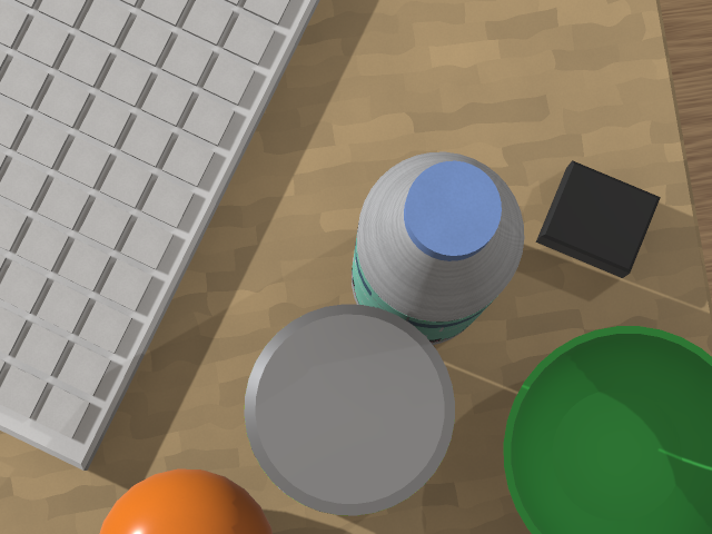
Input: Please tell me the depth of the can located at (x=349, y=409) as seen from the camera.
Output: Around 583 millimeters
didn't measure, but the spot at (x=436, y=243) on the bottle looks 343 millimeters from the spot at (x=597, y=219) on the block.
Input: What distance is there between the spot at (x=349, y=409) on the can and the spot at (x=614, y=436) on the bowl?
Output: Around 153 millimeters
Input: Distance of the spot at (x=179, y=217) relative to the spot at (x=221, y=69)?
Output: Around 64 millimeters
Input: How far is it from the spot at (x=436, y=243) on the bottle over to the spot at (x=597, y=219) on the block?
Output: Around 181 millimeters
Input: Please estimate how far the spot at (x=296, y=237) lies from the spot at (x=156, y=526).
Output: Around 143 millimeters
